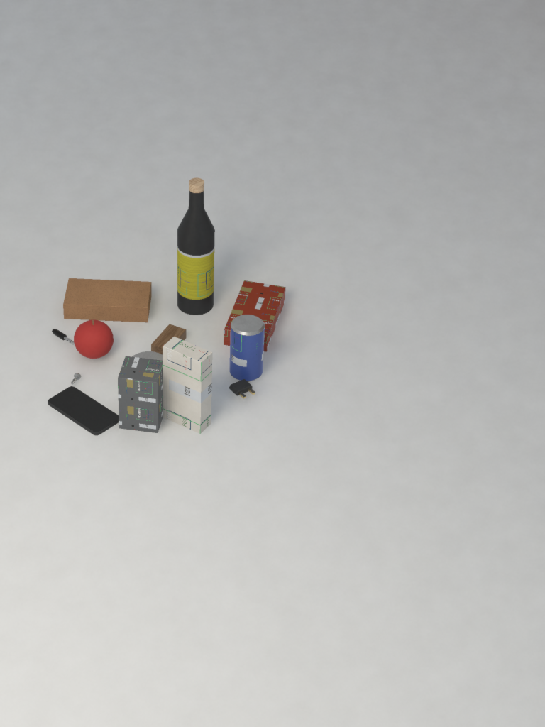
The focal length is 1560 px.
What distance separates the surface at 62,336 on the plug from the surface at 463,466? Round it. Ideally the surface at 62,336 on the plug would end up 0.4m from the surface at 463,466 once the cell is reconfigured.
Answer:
around 0.9m
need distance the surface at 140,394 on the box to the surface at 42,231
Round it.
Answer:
around 0.7m
